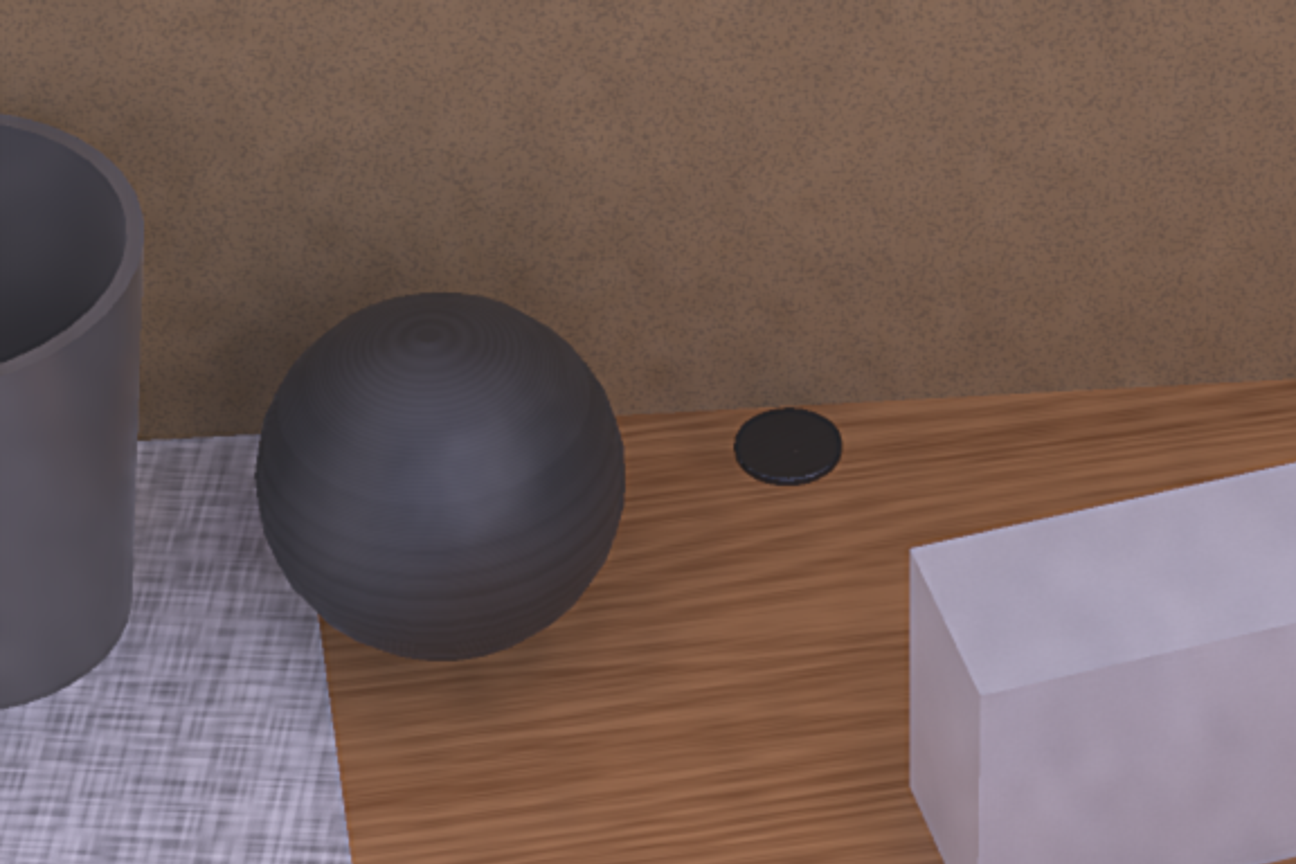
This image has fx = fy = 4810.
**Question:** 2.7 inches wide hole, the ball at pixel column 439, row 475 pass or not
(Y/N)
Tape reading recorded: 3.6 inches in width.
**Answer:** N

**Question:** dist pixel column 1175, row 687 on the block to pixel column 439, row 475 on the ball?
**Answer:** ~7.4 inches

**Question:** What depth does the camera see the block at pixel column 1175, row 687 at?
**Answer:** ~44.5 inches

